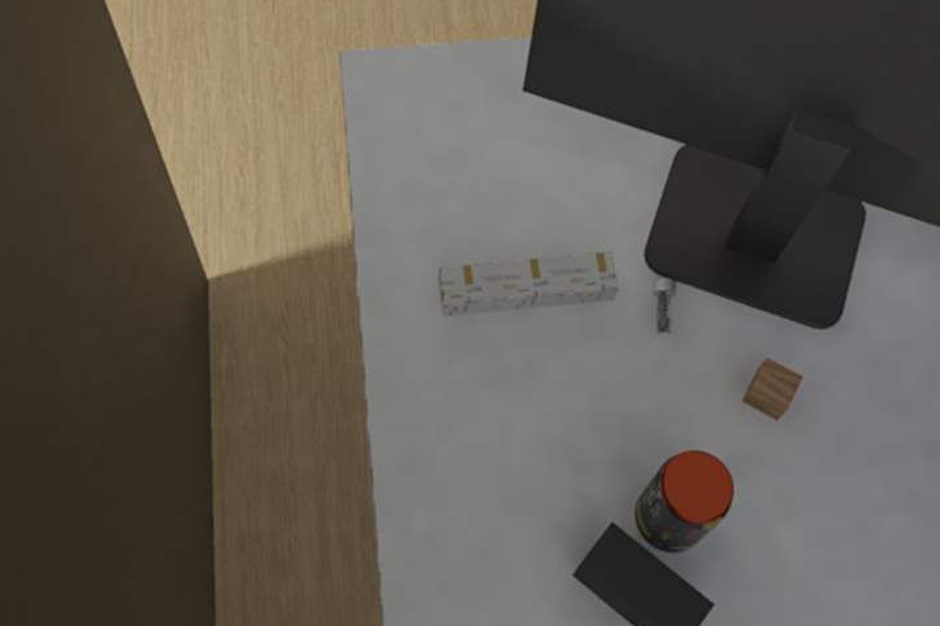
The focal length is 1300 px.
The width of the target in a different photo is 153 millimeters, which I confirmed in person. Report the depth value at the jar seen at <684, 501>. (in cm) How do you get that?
Real span ≈ 6.5 cm
Edges: (656, 474), (710, 528)
Apparent span = √((710 − 656)² + (528 − 474)²) = 76 px
Depth = focal length × real span ÷ apparent span = 1300 × 6.5 ÷ 76 = 111.2 cm
